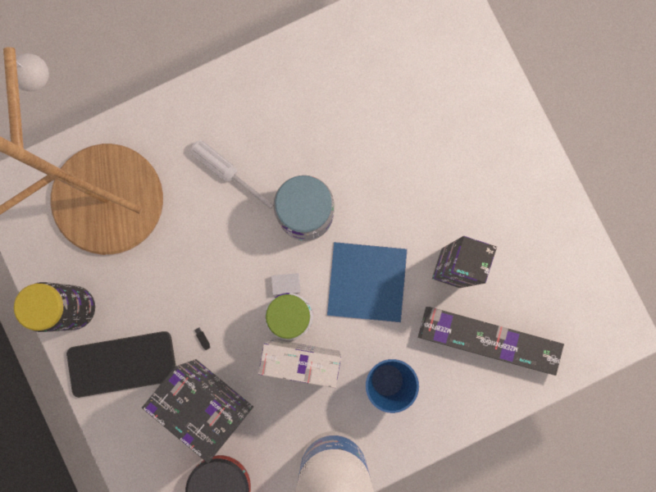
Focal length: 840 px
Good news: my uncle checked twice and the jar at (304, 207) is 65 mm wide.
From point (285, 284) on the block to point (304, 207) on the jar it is 117 mm.
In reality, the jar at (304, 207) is 65 mm wide.
